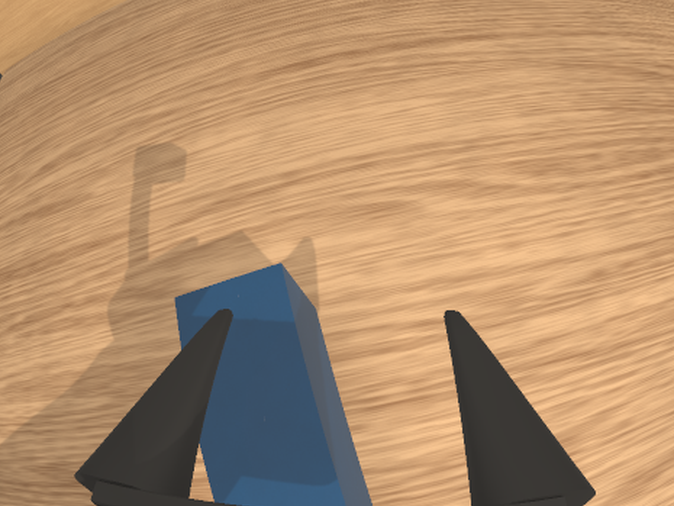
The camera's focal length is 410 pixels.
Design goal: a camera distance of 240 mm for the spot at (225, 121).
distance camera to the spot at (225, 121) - 324 mm
